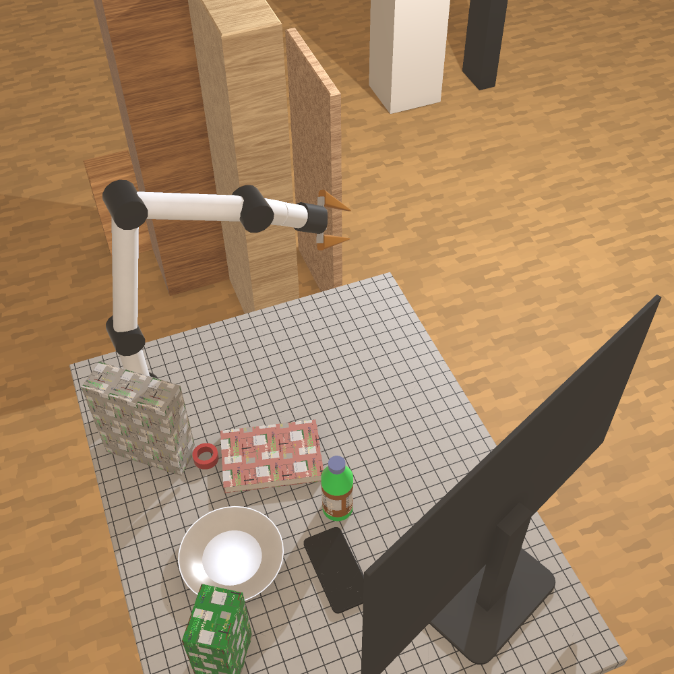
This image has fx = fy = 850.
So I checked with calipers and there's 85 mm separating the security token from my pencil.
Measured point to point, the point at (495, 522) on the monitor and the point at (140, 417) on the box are 660 mm apart.
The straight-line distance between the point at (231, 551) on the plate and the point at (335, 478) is 240 mm.
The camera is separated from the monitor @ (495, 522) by 1250 mm.
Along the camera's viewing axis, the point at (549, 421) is 1156 mm out.
